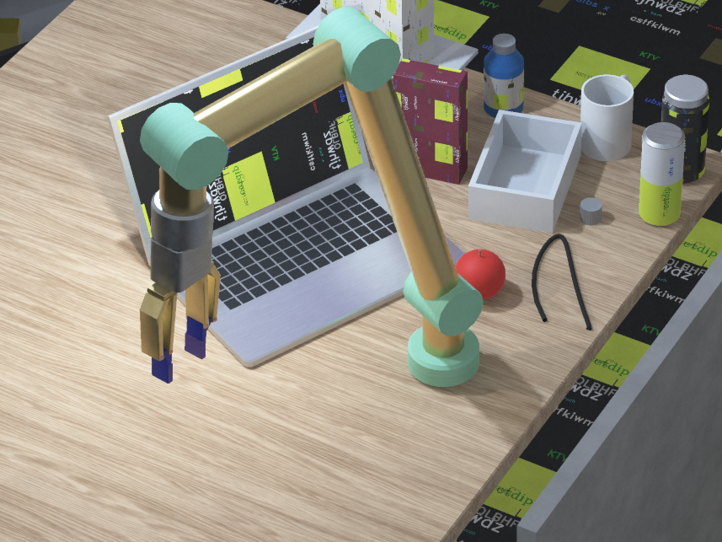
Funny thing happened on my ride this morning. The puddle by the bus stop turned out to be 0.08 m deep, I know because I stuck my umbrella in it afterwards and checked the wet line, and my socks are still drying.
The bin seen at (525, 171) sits 3.91 m from the camera.
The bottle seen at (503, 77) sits 3.96 m from the camera.
